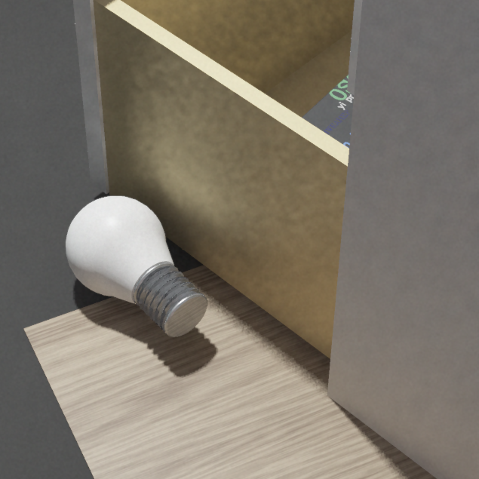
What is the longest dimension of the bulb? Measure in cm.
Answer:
Looks like 7.6 centimetres.
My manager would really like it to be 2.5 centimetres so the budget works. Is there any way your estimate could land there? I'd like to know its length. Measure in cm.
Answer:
Looks like 7.6 centimetres.
